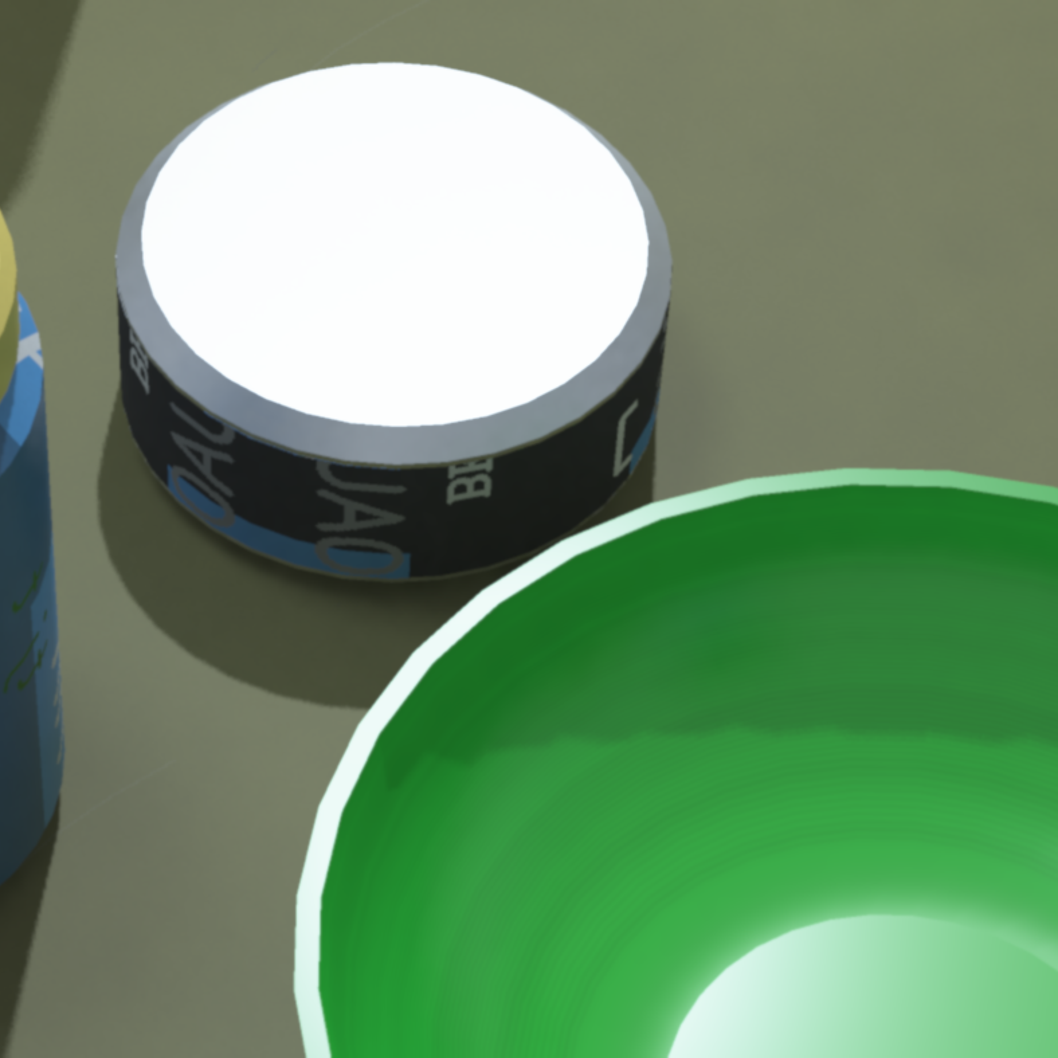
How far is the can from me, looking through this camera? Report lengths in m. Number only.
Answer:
0.621
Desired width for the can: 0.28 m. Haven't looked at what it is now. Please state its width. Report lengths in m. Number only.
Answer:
0.083
